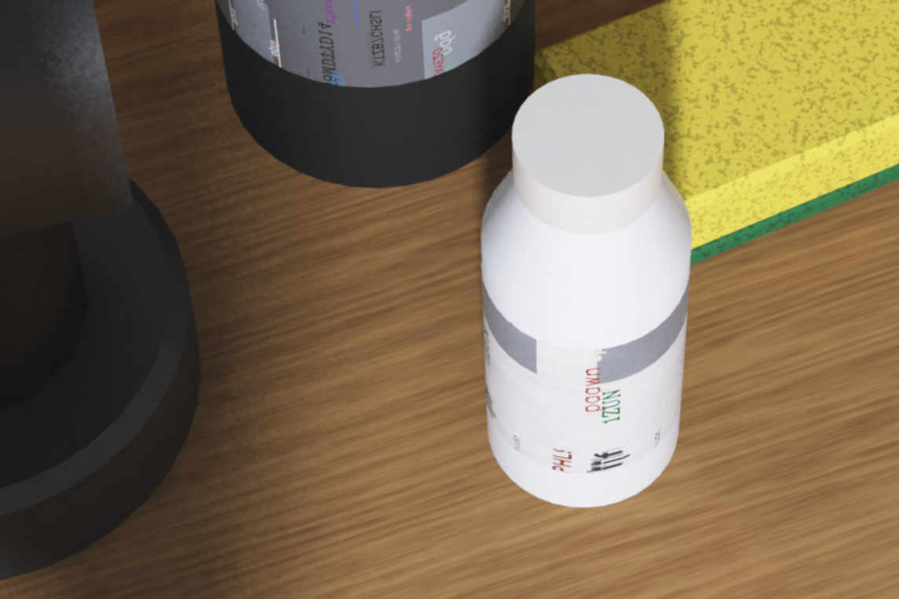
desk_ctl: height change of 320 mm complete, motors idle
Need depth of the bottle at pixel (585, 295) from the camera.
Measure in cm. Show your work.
True size ≈ 4.2 cm
Edges: (482, 290), (688, 290)
Apparent size = 688 - 482 = 206 px
Focal length ≈ 3130 px
Distance from the camera = focal length · true size / apparent size = 3130 · 4.2 / 206 = 63.8 cm
